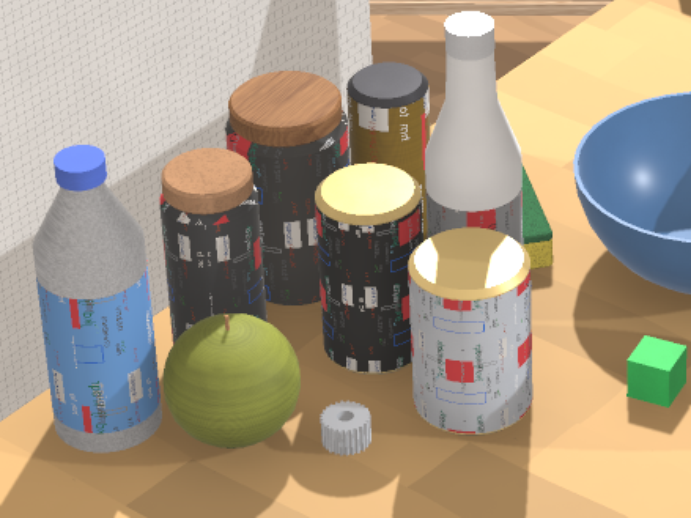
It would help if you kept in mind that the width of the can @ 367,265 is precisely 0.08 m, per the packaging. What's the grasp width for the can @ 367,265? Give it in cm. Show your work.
True span ~ 8.0 cm (as stated)
Answer: 8.0 cm
